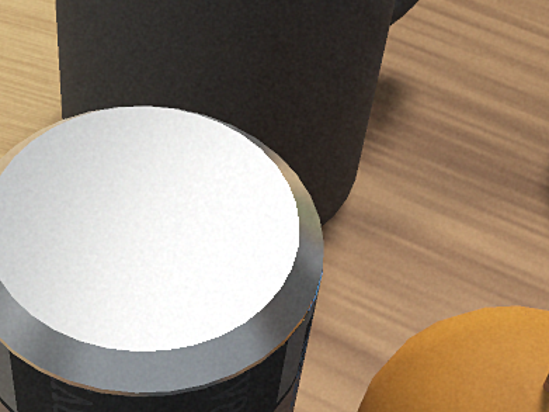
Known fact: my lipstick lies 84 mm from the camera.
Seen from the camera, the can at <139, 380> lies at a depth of 167 mm.
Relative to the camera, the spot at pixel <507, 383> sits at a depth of 255 mm.
